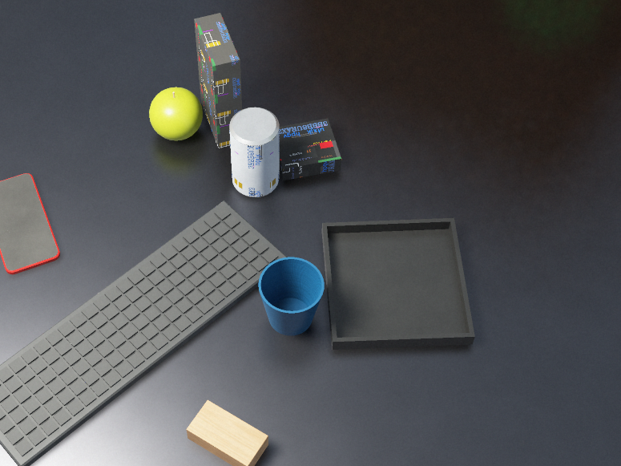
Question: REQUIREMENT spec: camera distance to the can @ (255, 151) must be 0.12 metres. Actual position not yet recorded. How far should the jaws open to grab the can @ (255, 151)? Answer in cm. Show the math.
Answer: Distance from the camera ≈ 141.2 cm
Edges: (231, 152), (278, 152)
Size in the image = 278 - 231 = 47 px
Focal length ≈ 1060 px
True size = distance from the camera × size in the image / focal length = 141.2 × 47 / 1060 = 6.3 cm
